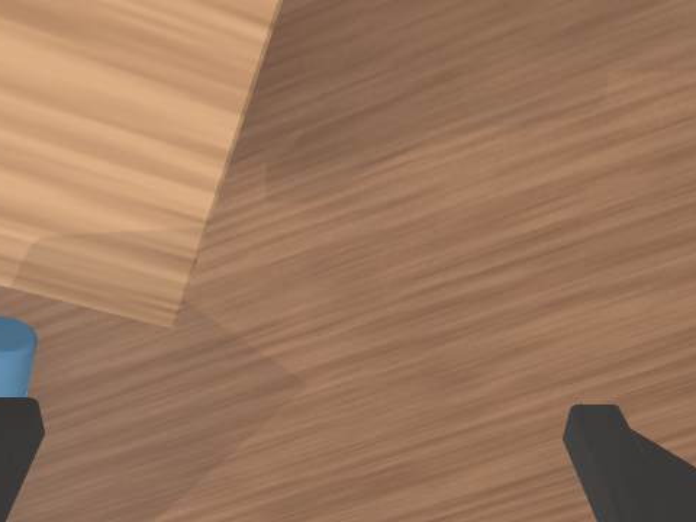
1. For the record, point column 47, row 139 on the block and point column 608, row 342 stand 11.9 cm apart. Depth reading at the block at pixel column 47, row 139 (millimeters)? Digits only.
73
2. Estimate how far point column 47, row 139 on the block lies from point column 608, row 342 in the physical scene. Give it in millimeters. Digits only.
119
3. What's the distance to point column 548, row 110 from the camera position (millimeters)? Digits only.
125
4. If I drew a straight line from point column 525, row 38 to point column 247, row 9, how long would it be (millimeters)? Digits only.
63
